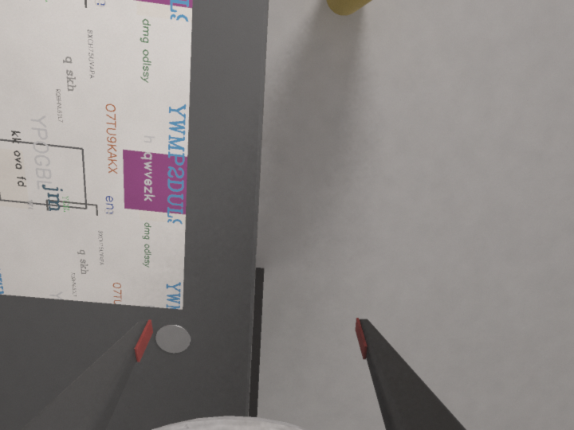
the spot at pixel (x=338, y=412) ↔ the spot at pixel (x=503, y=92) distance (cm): 114
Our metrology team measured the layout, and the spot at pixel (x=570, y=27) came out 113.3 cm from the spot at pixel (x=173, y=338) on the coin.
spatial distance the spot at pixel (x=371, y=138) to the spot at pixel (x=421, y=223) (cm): 28.8
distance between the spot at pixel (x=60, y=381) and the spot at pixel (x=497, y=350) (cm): 134.1
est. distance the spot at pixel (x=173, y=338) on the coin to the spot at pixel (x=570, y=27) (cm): 113.3
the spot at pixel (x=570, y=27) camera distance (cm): 92.8
